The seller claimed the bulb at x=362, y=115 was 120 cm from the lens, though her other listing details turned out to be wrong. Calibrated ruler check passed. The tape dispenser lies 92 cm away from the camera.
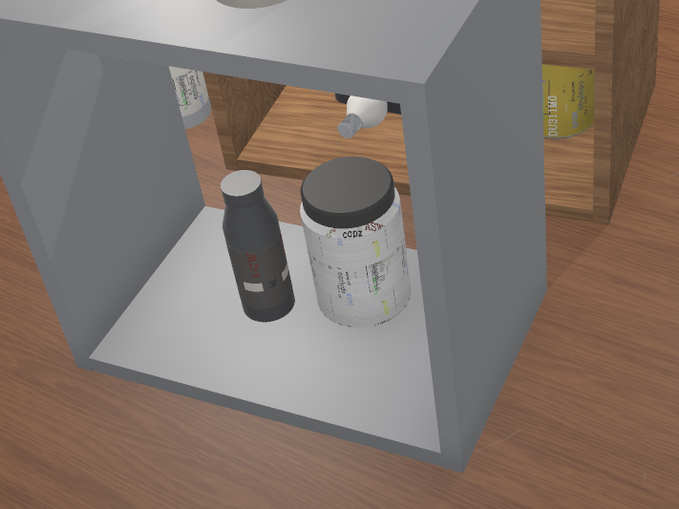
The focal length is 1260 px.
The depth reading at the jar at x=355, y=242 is 90.7 cm.
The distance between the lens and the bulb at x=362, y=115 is 113.9 cm.
